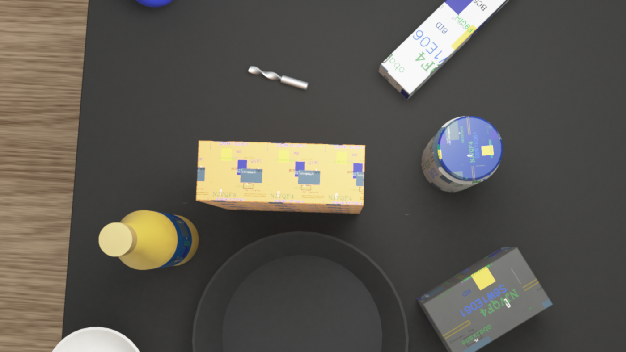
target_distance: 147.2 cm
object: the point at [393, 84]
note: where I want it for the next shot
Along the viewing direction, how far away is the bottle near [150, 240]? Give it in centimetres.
73.3
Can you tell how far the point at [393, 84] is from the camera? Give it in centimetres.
90.5
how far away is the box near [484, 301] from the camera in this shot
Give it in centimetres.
80.8
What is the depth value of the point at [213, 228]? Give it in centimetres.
90.7
